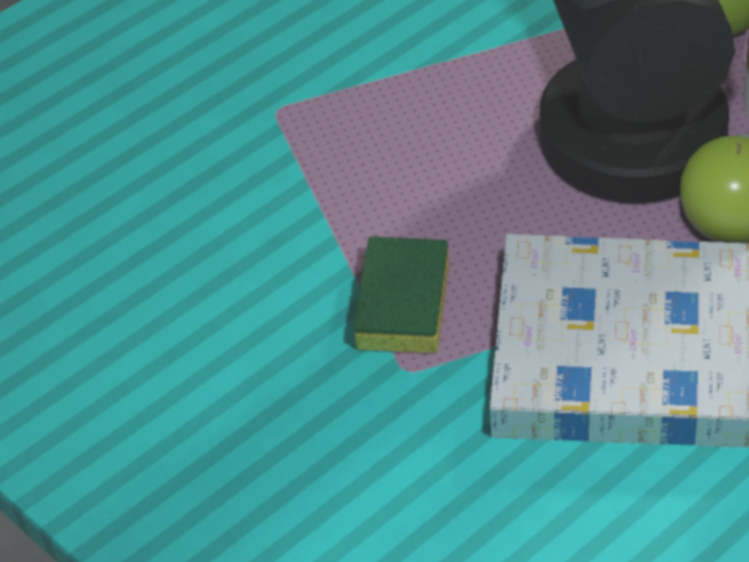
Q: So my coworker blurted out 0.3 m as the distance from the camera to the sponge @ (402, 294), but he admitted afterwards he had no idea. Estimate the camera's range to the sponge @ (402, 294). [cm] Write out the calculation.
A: Actual size ~ 5.9 cm
Edges: (359, 289), (443, 299)
Size in the image = sqrt((443 - 359)**2 + (299 - 289)**2) = 85 px
Focal length ~ 2000 px
Distance = focal length * actual size / size in the image = 2000 * 5.9 / 85 = 138.8 cm
